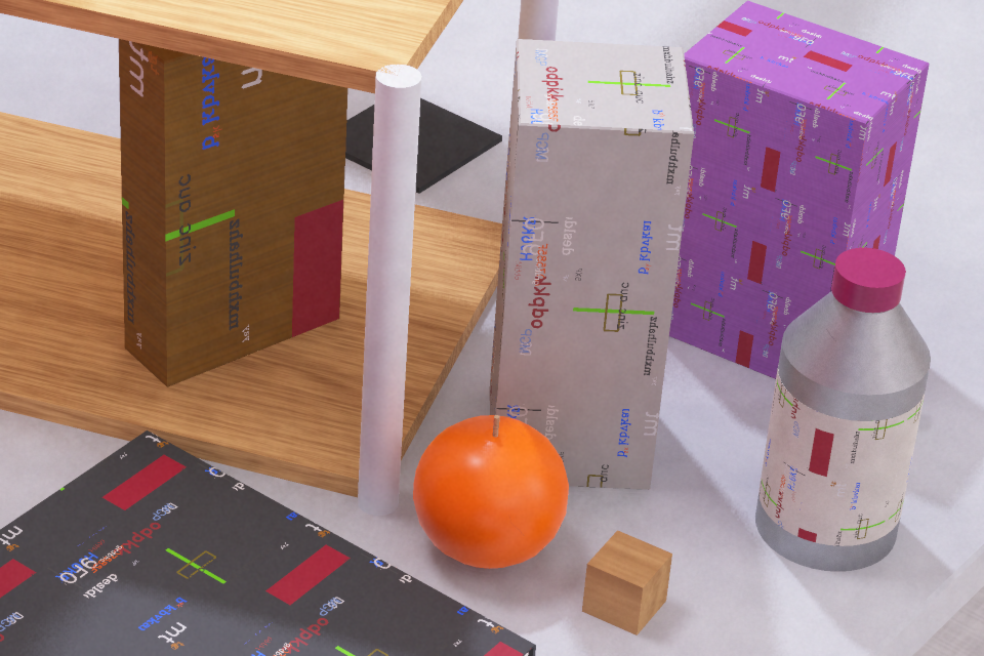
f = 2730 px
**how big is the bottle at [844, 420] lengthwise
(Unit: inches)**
5.9 inches.

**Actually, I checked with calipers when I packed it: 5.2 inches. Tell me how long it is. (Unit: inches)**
5.2 inches.

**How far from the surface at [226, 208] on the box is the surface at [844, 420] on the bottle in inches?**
10.3 inches.

